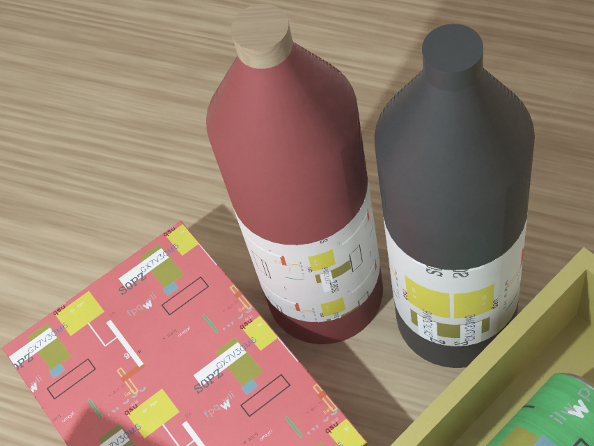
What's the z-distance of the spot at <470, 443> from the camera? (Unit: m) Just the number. 0.764
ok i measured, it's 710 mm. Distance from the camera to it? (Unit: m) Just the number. 0.71
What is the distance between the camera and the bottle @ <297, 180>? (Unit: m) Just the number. 0.575
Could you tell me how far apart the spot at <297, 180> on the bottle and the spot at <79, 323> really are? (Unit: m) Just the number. 0.228
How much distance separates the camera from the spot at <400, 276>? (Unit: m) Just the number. 0.659
